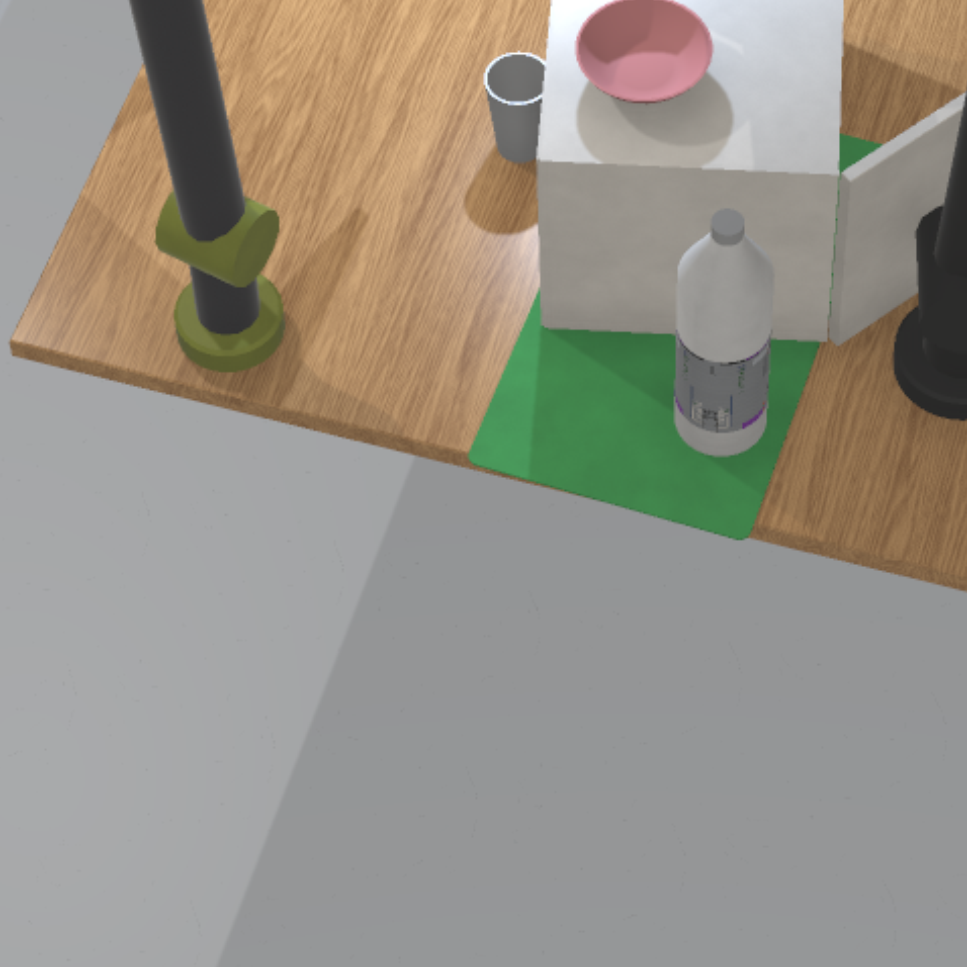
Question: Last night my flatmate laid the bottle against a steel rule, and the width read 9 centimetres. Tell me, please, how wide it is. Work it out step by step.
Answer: Actual size = 9.0 cm, as given
No estimate is needed, so the answer is 9.0 cm.
